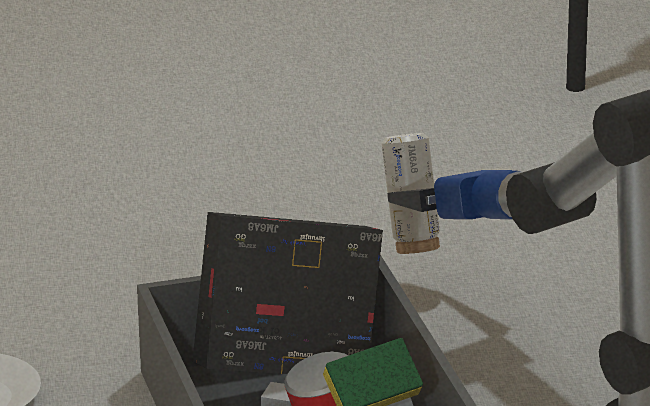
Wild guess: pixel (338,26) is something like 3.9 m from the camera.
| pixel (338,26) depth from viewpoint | 4.39 m |
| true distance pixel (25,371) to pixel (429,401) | 0.5 m |
